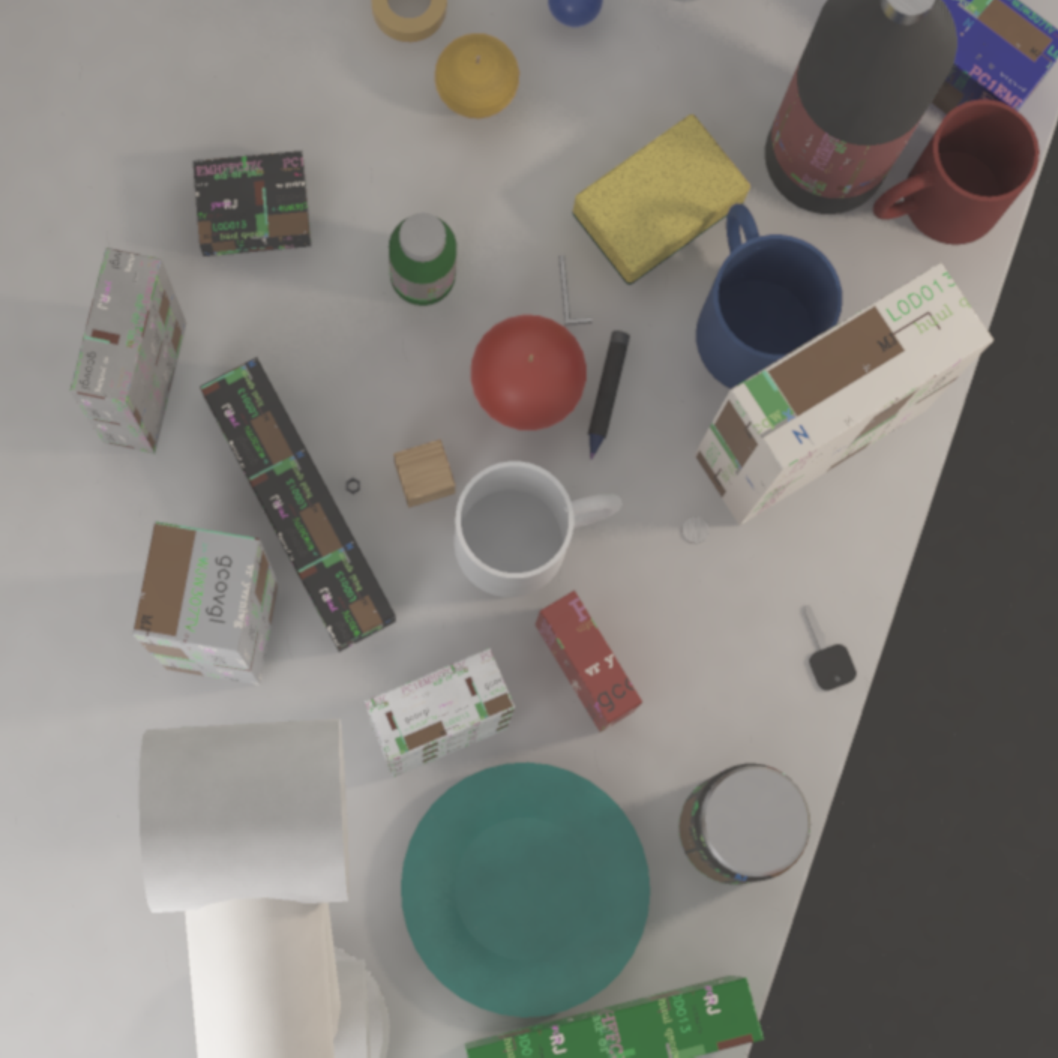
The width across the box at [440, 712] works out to 0.08 m.
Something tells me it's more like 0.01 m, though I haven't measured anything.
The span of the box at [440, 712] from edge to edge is 0.08 m.
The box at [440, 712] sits 1.49 m from the camera.
